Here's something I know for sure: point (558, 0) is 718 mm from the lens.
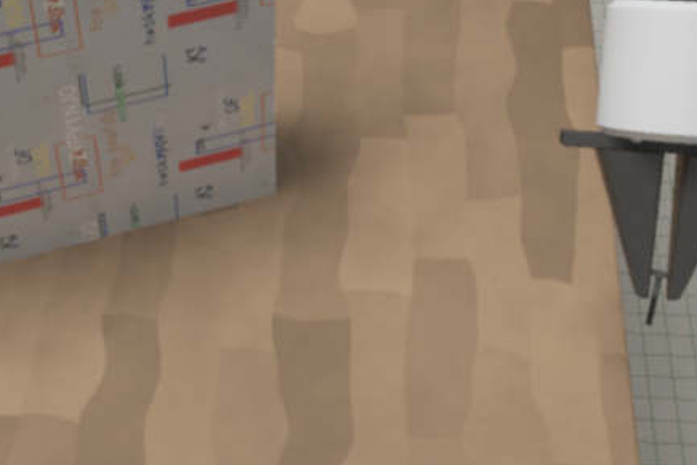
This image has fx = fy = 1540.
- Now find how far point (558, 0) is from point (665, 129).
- ~231 mm
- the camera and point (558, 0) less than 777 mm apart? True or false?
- True
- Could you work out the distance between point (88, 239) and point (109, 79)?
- ~93 mm
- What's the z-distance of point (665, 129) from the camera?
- ~499 mm
